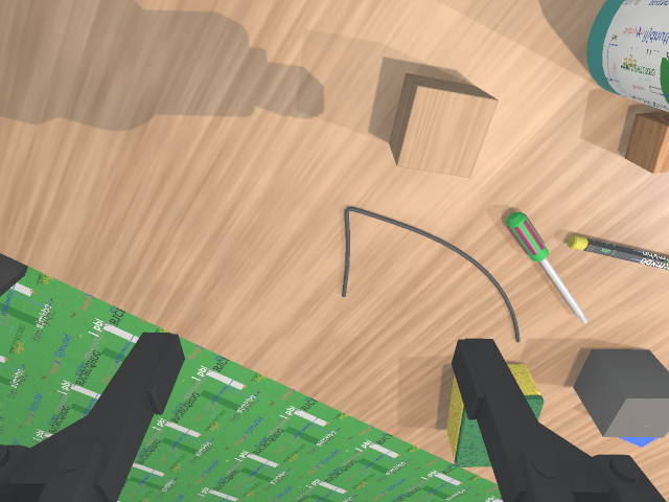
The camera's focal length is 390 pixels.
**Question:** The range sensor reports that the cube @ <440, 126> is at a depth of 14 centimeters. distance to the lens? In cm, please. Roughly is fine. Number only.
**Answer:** 14

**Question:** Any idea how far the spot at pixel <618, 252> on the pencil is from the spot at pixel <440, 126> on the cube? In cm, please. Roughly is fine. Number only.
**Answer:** 12

